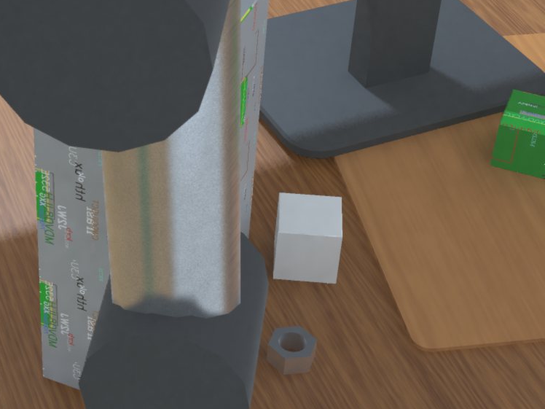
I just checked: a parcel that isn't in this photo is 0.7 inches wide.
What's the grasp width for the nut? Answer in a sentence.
It measures about 1.1 inches.
